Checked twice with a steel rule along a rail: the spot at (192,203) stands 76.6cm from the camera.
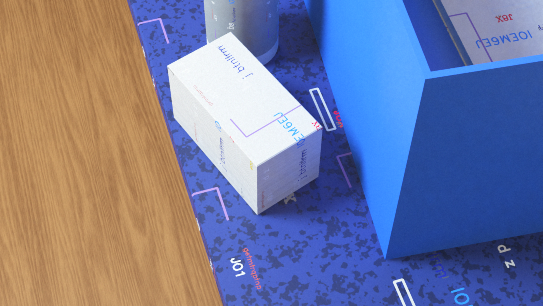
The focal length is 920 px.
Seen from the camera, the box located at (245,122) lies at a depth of 71.2cm.
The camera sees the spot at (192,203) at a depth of 76.6cm.
